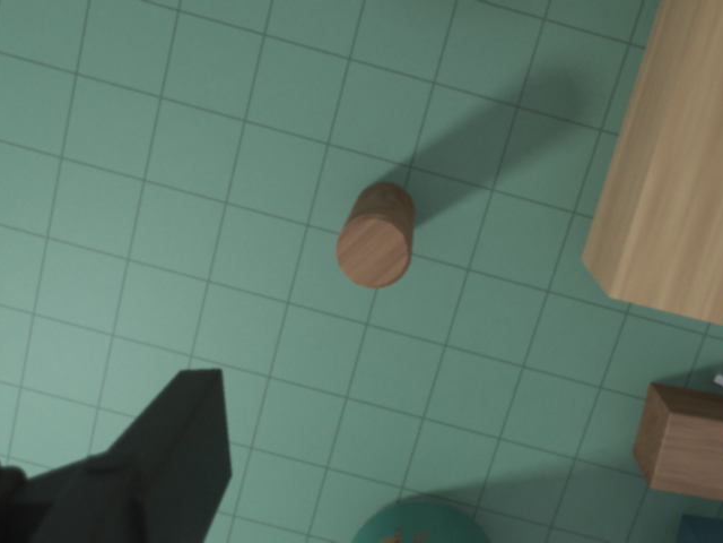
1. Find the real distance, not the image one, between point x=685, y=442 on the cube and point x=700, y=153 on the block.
11.6 centimeters
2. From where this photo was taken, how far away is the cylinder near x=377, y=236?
27.6 centimeters
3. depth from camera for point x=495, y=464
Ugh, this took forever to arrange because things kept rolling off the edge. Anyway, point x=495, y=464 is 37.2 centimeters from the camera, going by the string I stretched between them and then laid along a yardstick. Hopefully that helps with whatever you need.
37.2 centimeters
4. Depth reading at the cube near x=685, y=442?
32.9 centimeters
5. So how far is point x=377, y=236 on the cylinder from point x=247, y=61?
10.6 centimeters
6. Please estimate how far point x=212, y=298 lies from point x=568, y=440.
16.1 centimeters
